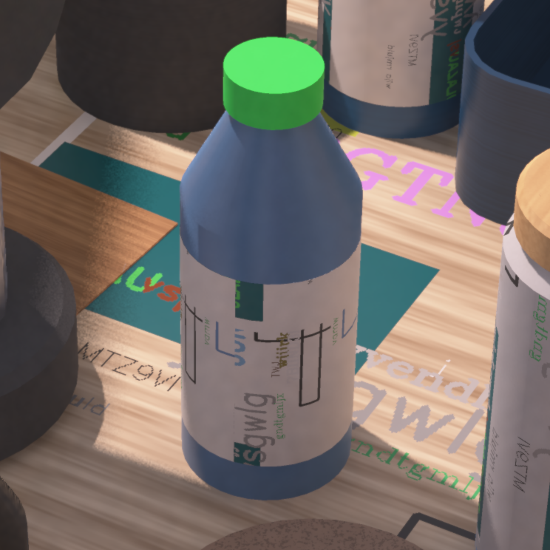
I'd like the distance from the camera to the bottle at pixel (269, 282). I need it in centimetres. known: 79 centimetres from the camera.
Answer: 79 centimetres.
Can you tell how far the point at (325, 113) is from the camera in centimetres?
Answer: 102 centimetres.
